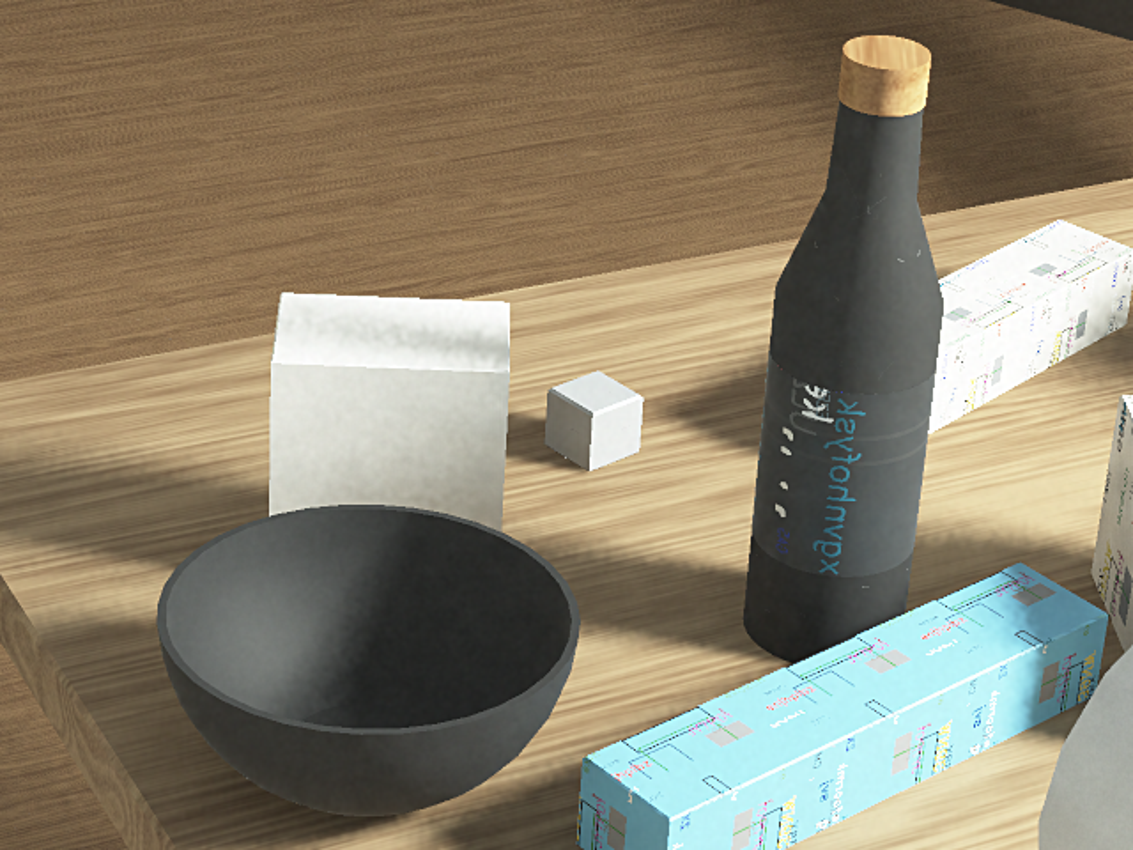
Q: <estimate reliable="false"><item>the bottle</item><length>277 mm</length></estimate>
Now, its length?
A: About 228 mm
